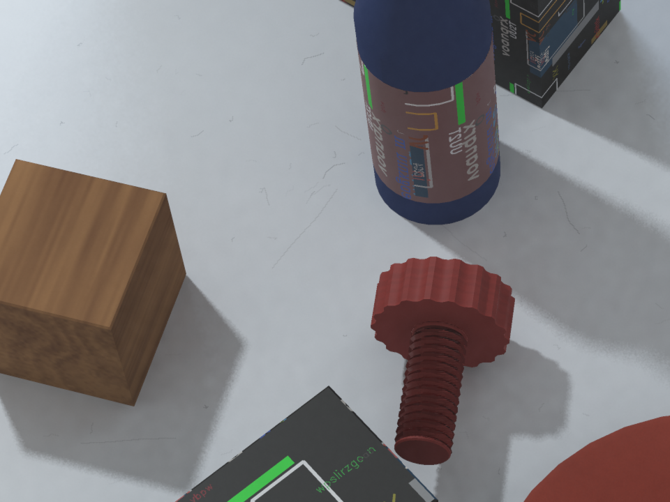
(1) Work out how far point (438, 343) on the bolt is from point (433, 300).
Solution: 1.7 cm
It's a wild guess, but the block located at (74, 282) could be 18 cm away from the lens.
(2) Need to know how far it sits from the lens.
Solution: 97.9 cm
